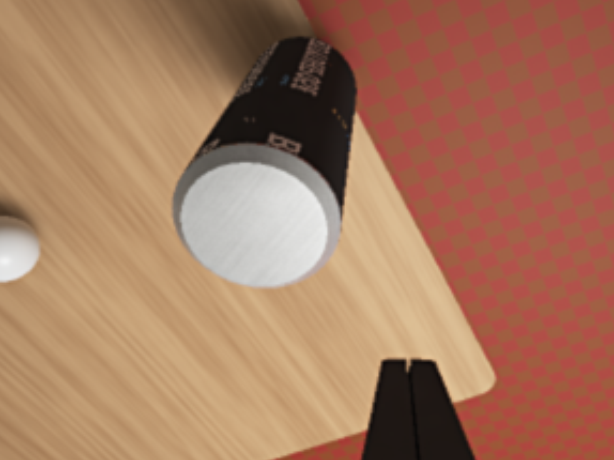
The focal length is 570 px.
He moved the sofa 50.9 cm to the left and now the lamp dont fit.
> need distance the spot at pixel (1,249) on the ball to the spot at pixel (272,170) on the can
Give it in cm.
about 22.4 cm
